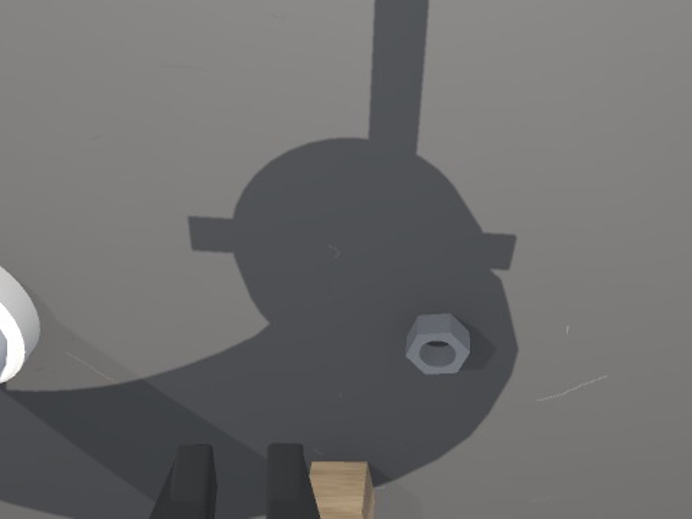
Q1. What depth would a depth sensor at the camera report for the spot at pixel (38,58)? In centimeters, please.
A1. 26.7

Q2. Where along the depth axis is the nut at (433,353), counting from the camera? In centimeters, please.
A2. 33.1

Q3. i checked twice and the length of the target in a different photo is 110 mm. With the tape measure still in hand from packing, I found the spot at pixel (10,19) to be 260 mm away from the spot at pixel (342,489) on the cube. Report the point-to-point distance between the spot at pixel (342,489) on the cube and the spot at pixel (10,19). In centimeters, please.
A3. 26

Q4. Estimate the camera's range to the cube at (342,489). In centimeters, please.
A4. 34.9

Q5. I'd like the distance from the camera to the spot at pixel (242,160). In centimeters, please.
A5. 26

